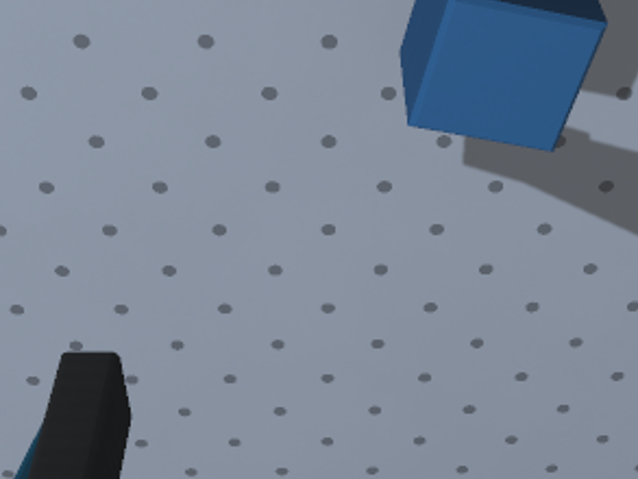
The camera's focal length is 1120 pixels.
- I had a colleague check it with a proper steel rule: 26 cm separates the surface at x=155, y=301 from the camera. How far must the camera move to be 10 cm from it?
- 16 cm.
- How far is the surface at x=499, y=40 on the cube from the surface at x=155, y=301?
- 11.3 cm.
